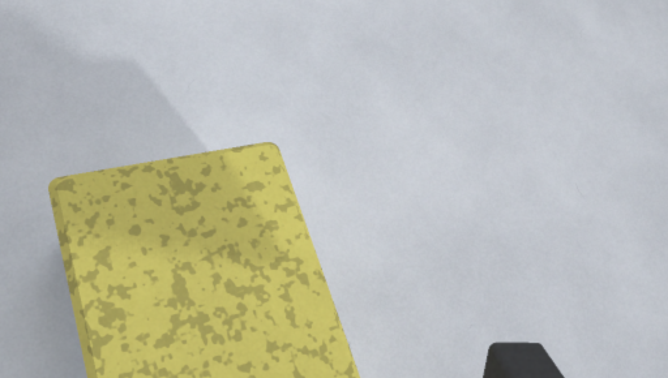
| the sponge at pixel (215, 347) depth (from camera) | 127 mm |
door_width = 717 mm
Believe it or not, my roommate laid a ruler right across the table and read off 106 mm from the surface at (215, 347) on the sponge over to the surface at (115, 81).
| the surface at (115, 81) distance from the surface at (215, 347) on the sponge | 106 mm |
